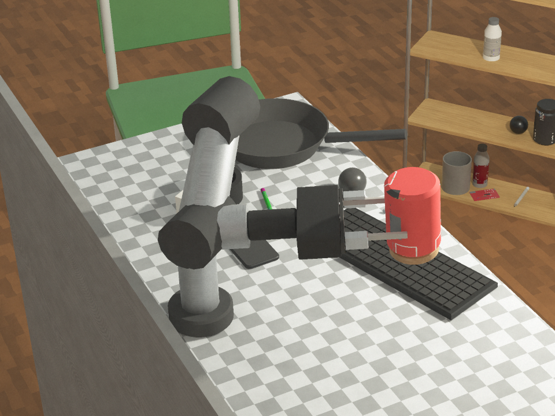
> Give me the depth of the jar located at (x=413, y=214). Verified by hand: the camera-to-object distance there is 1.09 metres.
1.09 metres
